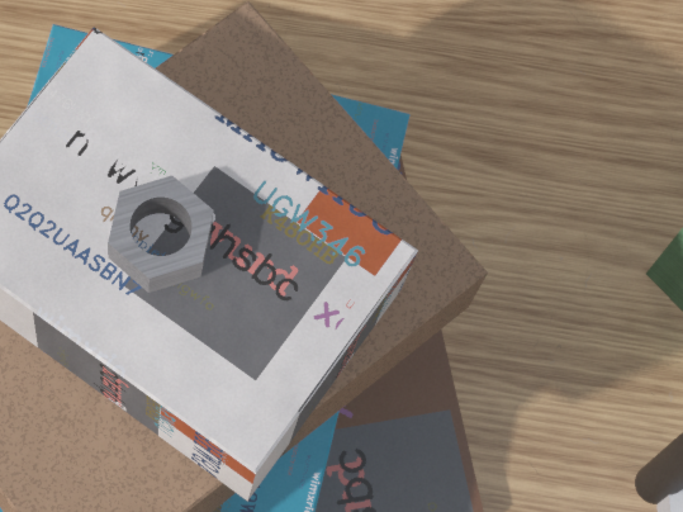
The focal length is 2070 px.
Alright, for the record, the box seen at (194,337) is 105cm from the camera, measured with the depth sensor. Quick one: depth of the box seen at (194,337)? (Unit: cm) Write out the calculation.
Distance = 105.0 cm (given)
There's nothing to calculate: the depth is 105.0 cm.
